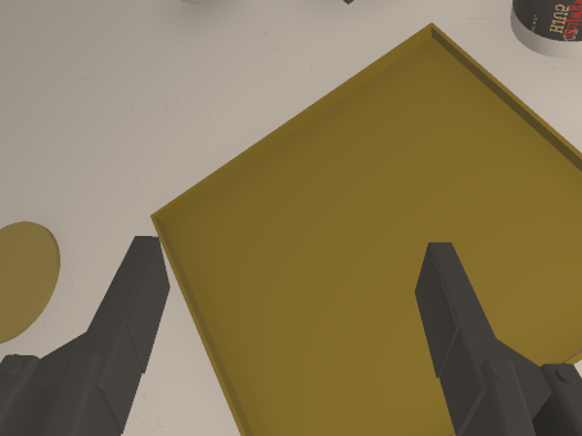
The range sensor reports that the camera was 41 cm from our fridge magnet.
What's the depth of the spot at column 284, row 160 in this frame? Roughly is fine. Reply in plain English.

The z-distance from the camera to the spot at column 284, row 160 is 30 cm.

